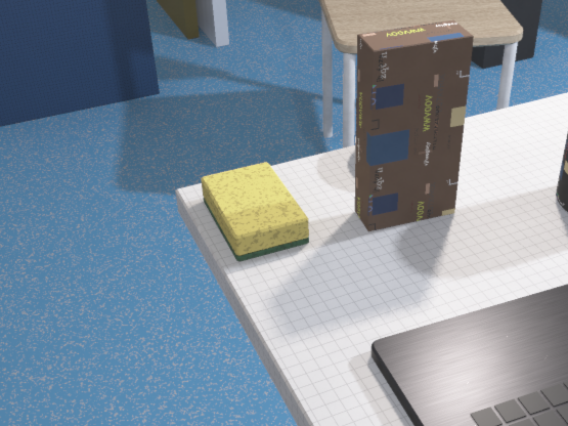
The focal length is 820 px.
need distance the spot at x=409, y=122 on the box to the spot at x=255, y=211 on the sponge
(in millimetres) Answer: 158 mm.
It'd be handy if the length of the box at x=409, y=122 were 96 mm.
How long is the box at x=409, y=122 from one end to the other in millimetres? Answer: 180 mm.
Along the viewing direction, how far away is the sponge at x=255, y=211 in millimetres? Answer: 731 mm.
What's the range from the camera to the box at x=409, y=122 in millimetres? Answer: 695 mm.
